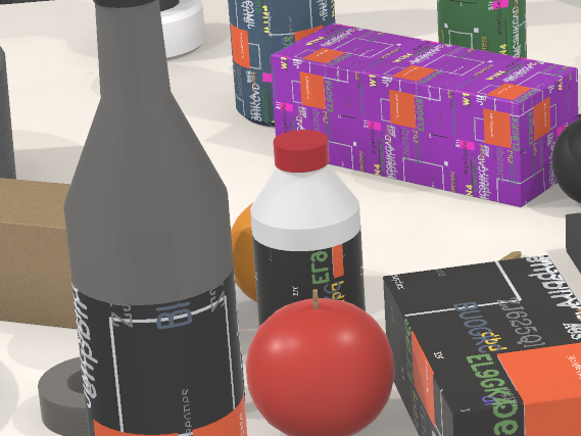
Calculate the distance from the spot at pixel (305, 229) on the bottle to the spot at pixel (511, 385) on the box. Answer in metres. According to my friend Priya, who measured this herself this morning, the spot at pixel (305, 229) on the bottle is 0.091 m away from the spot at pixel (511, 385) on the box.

You said it's 0.091 m.

